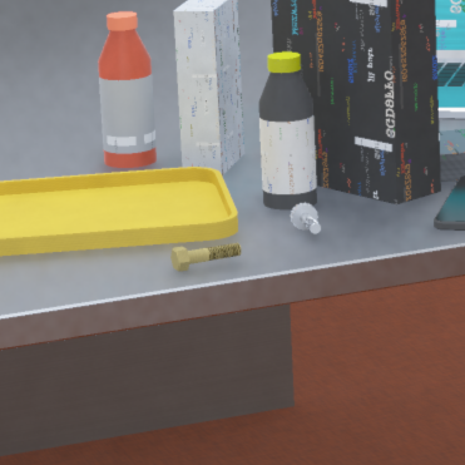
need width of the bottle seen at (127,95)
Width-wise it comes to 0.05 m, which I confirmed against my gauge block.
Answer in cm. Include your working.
True size ≈ 5.0 cm (your figure)
Answer: 5.0 cm
